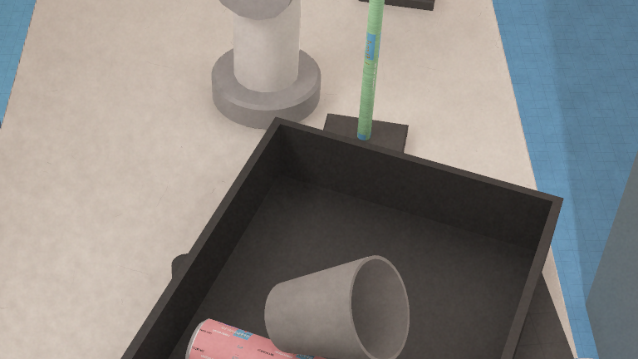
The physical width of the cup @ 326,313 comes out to 7.6 cm.
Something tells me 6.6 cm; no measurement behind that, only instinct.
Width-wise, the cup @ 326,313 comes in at 7.6 cm.
